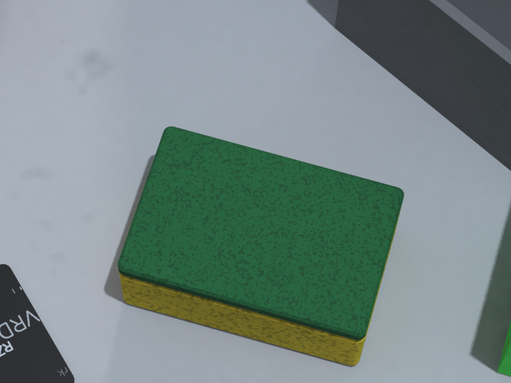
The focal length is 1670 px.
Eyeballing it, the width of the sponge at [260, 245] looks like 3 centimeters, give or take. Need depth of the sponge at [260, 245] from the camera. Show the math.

Physical span: about 8.9 cm
Endpoints: (135, 210), (382, 278)
Apparent span = sqrt((382 - 135)^2 + (278 - 210)^2) = 256 px
Depth = focal length * physical span / apparent span = 1670 * 8.9 / 256 = 58.1 cm
